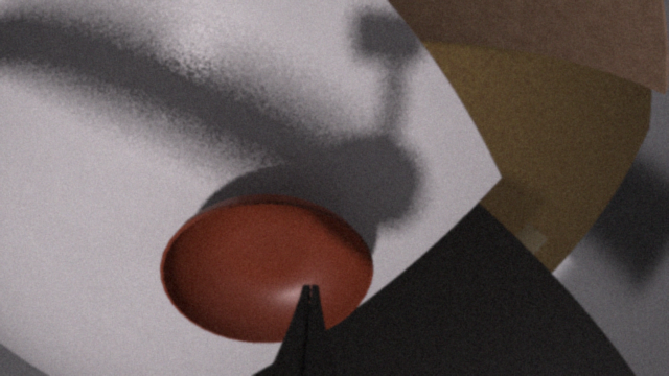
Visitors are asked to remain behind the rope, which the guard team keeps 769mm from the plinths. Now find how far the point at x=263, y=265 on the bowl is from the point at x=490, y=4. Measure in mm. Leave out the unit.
563
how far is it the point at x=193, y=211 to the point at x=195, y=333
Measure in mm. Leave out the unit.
226
